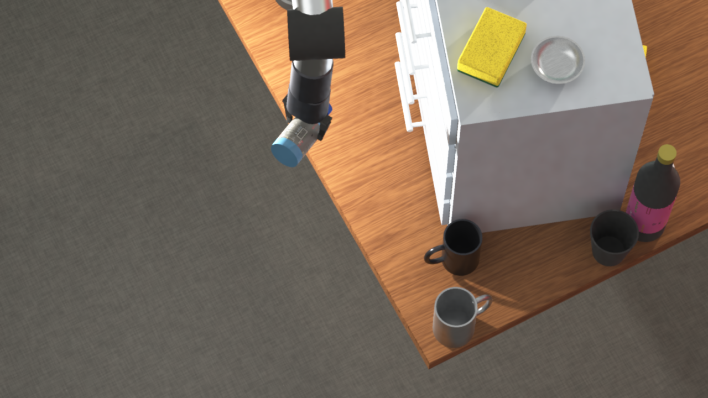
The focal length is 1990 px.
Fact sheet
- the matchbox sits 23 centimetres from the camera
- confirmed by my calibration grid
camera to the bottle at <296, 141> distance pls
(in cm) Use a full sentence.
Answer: The camera sees the bottle at <296, 141> at a depth of 323 centimetres.
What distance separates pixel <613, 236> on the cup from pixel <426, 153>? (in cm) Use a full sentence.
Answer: The Euclidean distance from pixel <613, 236> on the cup to pixel <426, 153> measures 37 centimetres.
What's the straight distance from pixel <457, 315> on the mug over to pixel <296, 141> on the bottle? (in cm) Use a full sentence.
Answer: As the crow flies, pixel <457, 315> on the mug to pixel <296, 141> on the bottle is 50 centimetres.
